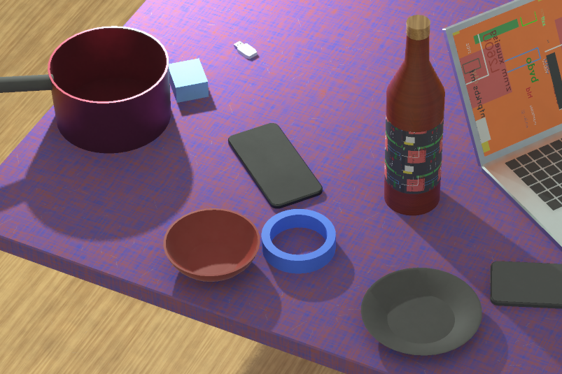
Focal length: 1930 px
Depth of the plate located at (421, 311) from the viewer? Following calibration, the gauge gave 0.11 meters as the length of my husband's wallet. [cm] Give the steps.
Actual size ≈ 15.3 cm
Endpoints: (361, 311), (481, 311)
Apparent size = 481 - 361 = 120 px
Depth = focal length × actual size / apparent size = 1930 × 15.3 / 120 = 246.1 cm
